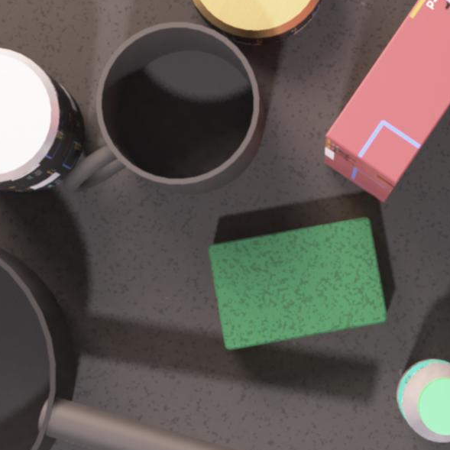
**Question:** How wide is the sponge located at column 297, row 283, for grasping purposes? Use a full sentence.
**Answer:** Edge to edge, the sponge located at column 297, row 283 spans 6.3 cm.

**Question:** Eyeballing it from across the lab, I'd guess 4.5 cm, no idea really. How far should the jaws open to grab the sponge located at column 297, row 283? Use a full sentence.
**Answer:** Edge to edge, the sponge located at column 297, row 283 spans 6.3 cm.

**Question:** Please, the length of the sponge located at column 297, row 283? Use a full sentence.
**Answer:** Along its longest axis, the sponge located at column 297, row 283 measures 9.6 cm.

